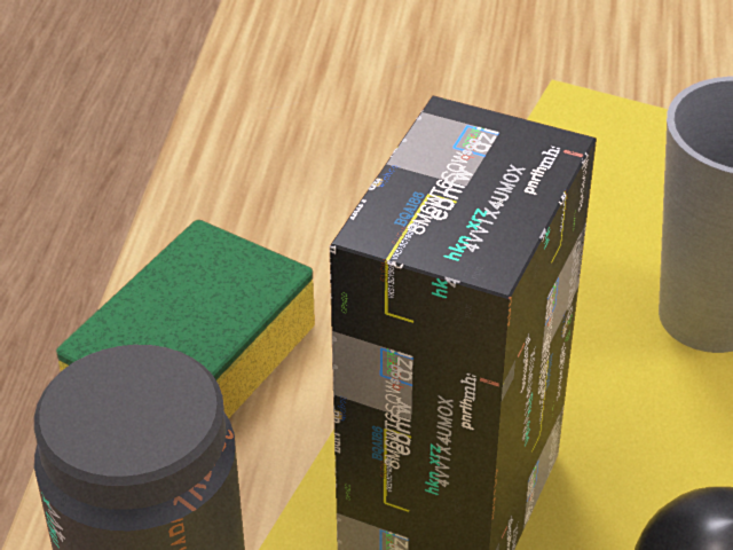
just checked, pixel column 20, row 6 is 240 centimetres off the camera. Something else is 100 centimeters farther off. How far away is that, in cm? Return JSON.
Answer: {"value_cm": 340}
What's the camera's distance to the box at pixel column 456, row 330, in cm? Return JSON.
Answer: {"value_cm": 51.9}
